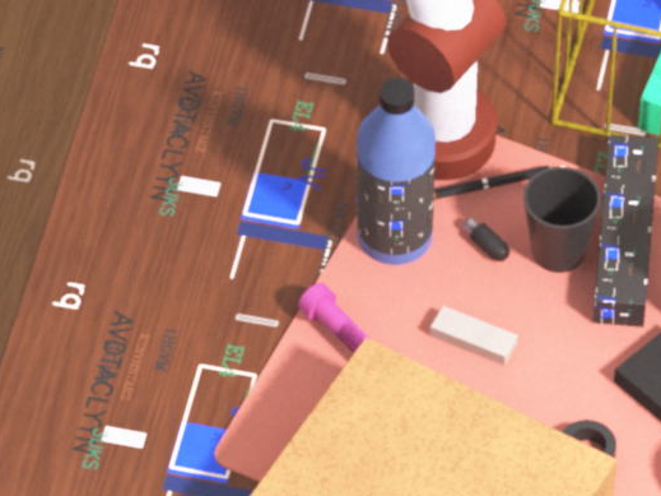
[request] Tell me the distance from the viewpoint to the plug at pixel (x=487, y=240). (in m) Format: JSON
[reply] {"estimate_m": 3.8}
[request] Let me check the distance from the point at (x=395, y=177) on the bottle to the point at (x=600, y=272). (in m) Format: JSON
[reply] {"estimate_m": 0.2}
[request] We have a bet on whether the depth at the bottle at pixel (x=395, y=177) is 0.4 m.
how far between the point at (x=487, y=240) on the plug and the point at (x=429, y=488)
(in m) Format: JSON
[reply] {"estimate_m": 0.3}
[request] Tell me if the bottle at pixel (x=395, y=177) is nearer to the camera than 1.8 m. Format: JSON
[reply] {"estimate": false}
